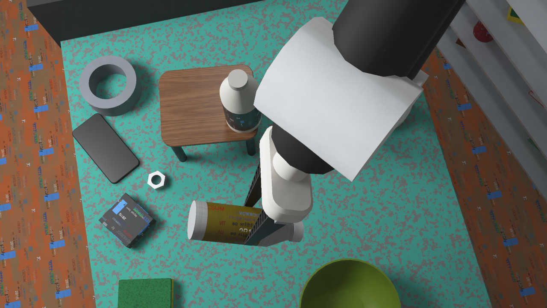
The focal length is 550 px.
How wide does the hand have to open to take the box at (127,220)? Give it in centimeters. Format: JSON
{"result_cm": 8.2}
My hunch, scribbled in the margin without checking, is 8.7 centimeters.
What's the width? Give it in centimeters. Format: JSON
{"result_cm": 8.2}
